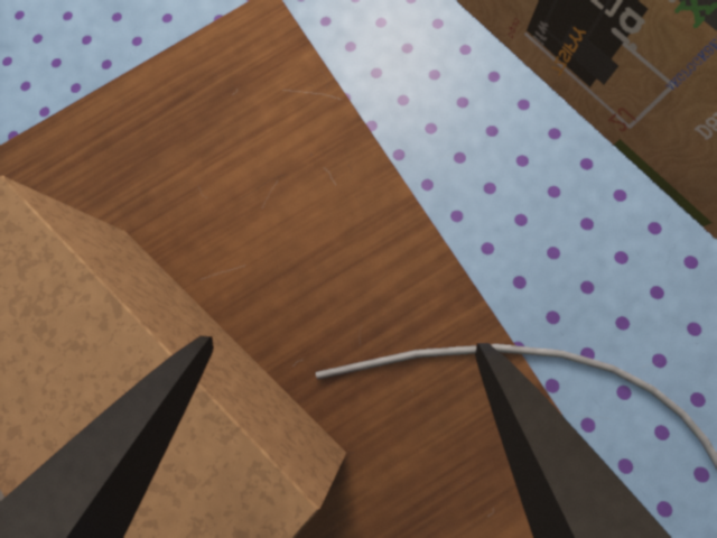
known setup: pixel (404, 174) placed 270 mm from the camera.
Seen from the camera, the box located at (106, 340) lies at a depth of 171 mm.
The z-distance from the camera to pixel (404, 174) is 270 mm.
